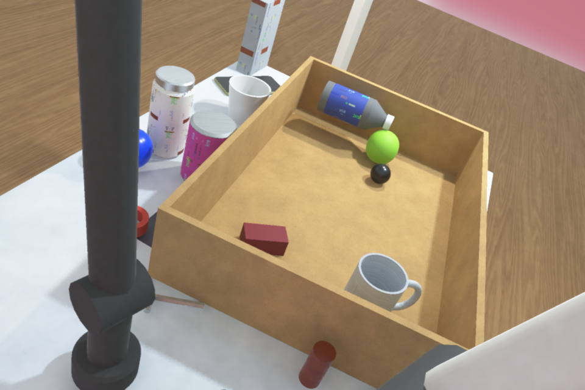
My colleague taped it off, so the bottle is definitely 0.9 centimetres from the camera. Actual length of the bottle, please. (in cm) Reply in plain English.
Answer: It comes to about 14.8 centimetres.
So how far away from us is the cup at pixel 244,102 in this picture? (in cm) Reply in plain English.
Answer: The depth is 94.5 centimetres.
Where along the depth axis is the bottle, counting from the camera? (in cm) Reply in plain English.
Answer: That 0.9 centimetres doesn't fit this picture. I'd estimate 97.3 centimetres.
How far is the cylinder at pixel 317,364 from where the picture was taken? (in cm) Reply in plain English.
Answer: 55.7 centimetres, roughly.
